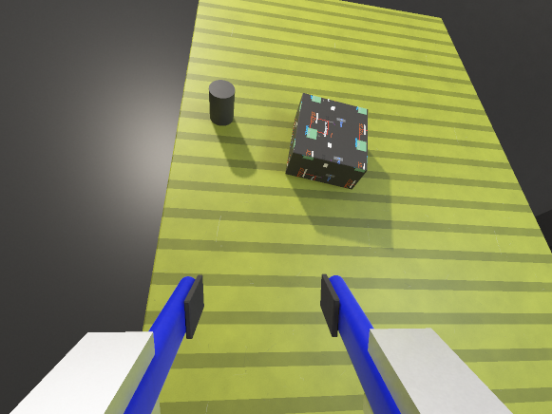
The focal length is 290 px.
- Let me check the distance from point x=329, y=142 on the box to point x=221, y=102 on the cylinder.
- 18.2 cm.
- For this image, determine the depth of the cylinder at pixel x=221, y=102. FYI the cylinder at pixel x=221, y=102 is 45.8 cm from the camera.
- 45.8 cm.
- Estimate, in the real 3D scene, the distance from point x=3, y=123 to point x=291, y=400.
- 178.3 cm.
